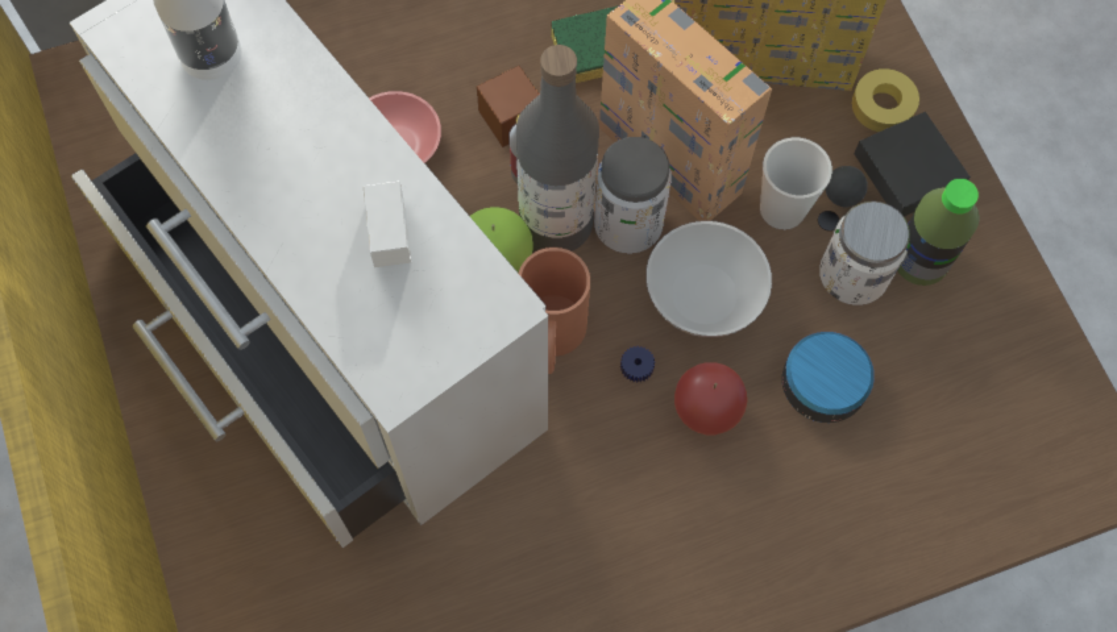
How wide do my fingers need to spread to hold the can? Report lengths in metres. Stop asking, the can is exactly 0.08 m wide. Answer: 0.08 m.
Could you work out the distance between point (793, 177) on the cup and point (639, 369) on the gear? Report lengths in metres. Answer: Approximately 0.25 m.
